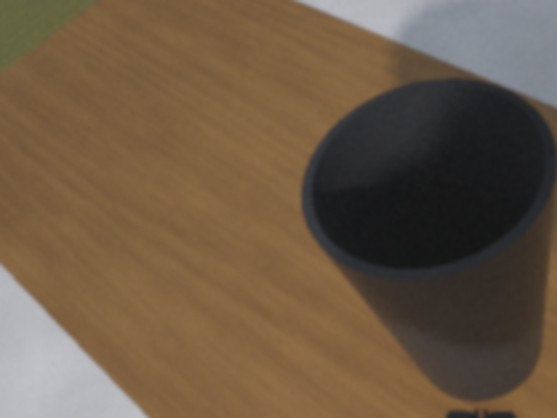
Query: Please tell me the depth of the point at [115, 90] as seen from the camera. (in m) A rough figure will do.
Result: 0.45m.
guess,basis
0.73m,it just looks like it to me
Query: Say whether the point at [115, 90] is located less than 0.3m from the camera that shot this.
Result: Nope.
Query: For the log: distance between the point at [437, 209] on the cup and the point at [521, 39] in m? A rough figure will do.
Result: 0.16m.
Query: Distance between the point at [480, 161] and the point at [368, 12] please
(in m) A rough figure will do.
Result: 0.22m.
